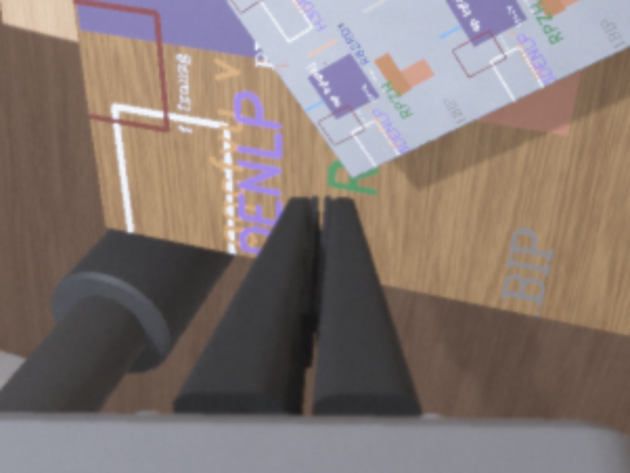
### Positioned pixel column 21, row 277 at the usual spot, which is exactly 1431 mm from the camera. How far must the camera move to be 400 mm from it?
1031 mm

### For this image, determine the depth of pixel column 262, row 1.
306 mm

